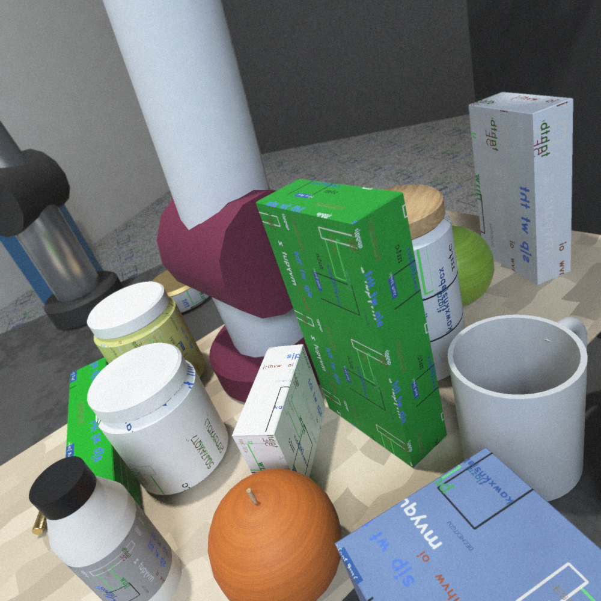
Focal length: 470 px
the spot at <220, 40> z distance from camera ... 12.2 in.
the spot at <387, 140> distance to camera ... 124.1 in.
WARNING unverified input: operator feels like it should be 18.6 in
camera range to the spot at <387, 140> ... 124.1 in.
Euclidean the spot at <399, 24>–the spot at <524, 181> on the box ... 121.6 in.
